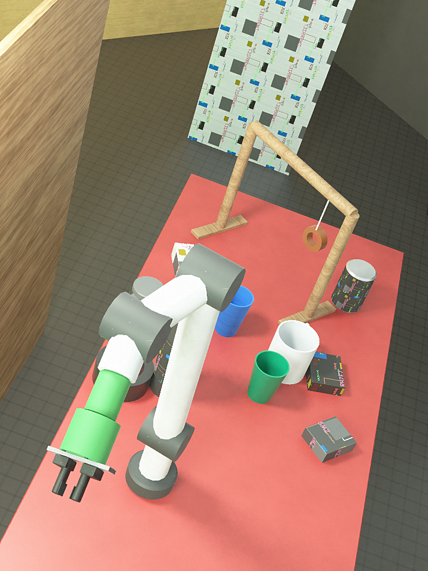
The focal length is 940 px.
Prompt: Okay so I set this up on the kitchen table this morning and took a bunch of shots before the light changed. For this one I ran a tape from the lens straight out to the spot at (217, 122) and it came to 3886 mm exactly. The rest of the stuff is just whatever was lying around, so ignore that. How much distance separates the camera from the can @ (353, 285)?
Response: around 2132 mm

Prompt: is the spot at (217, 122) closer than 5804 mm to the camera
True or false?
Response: true

